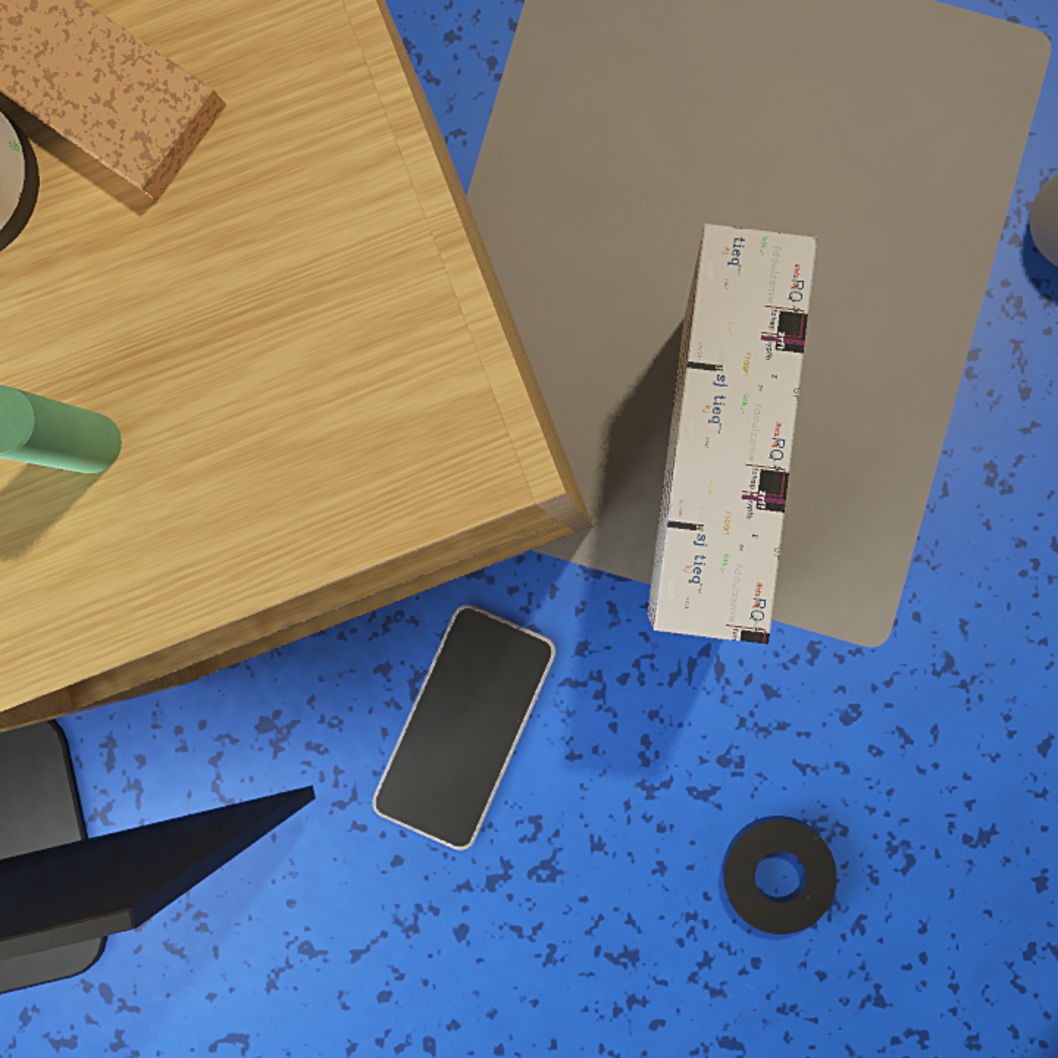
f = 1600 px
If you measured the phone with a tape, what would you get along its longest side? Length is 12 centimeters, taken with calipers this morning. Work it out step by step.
Actual size = 12.0 cm, as given
Answer: 12.0 cm
